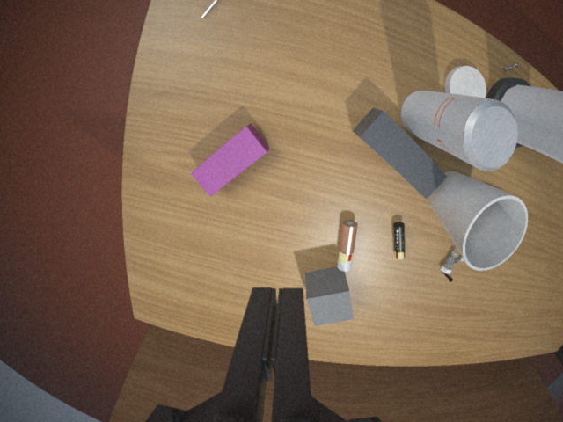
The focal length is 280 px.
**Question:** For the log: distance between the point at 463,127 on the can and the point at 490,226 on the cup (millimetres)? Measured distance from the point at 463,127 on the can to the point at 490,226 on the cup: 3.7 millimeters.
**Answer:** About 172 millimeters, going by the photo. Is 3.7 millimeters a typo?

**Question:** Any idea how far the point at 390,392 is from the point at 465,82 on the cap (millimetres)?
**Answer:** 647 millimeters

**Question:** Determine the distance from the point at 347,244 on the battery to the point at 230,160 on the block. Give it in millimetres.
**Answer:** 165 millimeters

